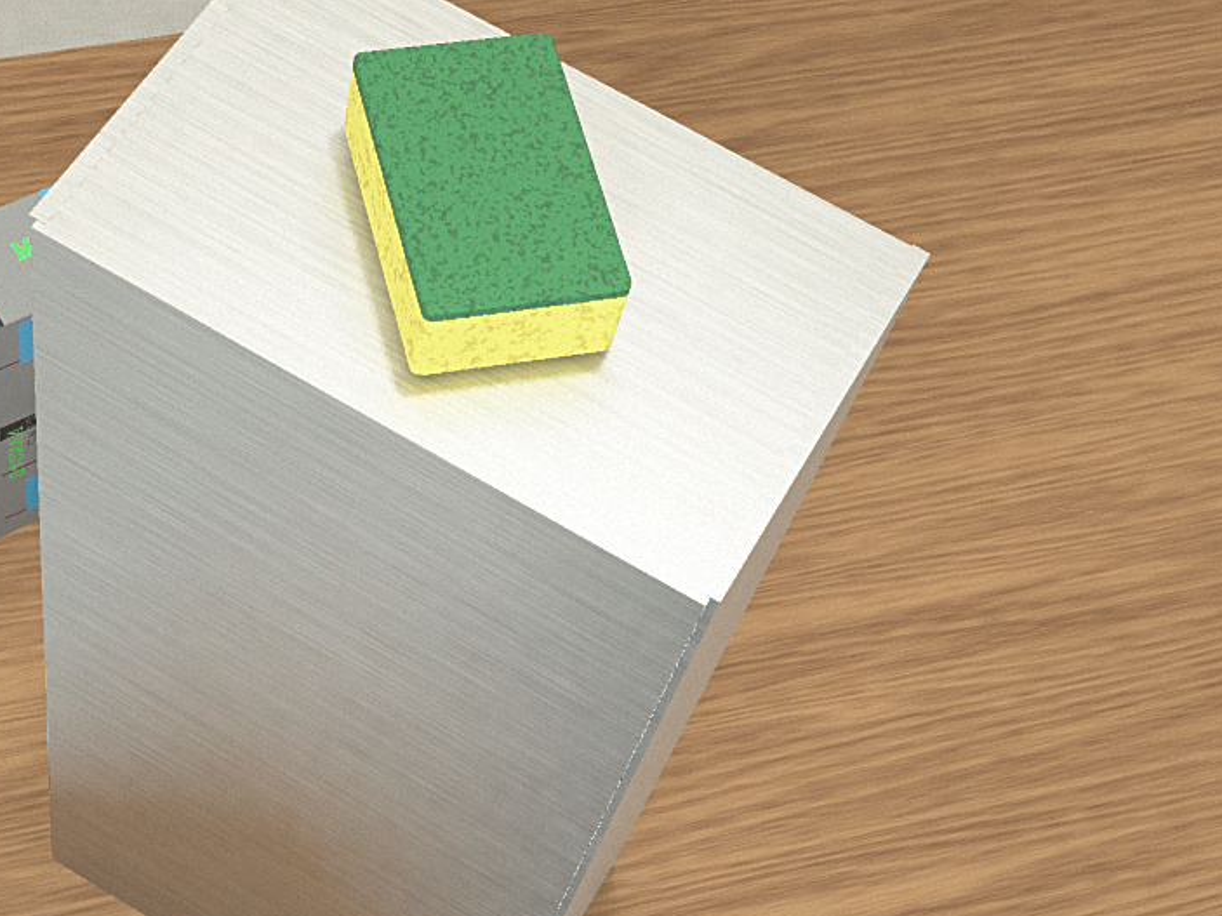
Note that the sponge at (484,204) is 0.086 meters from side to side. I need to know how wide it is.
0.086 meters
